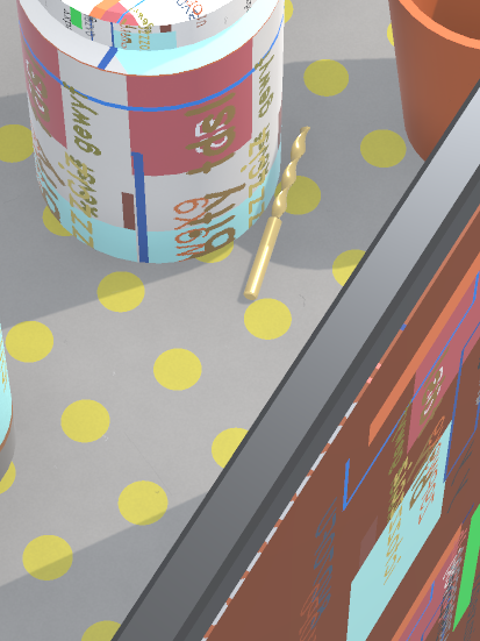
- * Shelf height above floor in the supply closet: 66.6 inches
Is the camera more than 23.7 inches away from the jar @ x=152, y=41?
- yes
